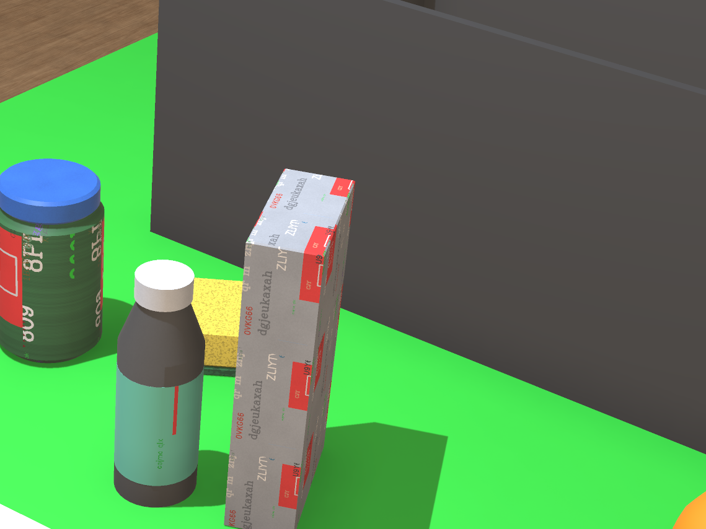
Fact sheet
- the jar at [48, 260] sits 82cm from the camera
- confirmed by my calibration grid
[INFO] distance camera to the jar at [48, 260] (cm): 82
